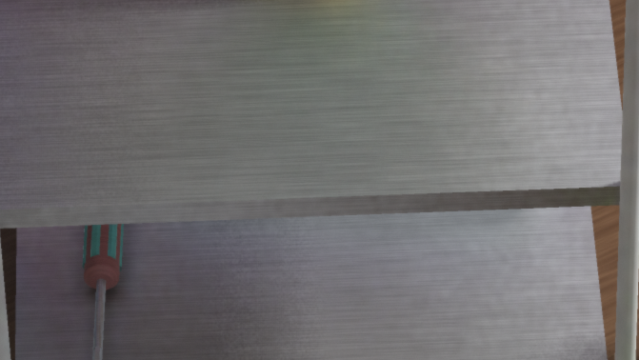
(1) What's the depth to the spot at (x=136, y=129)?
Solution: 221 cm
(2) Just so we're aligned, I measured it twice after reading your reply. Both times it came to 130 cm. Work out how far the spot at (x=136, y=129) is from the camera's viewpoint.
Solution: 130 cm
